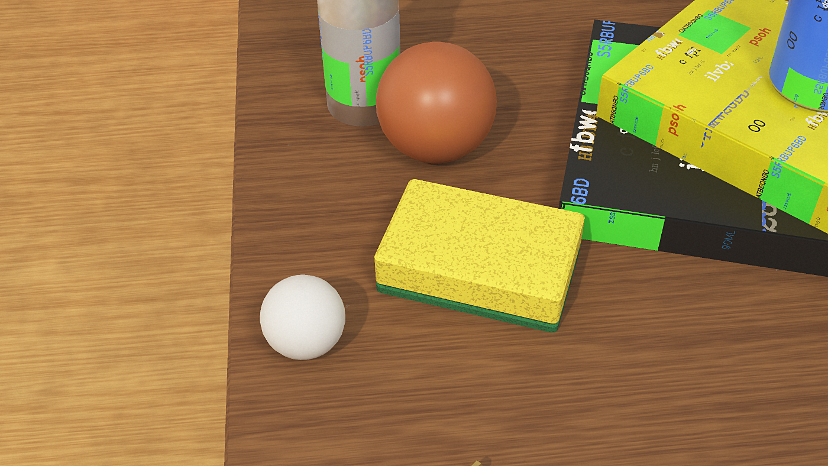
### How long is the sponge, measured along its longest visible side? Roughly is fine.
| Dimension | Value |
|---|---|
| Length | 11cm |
No need to estimate: it's 11cm.

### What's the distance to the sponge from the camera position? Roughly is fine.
59cm.

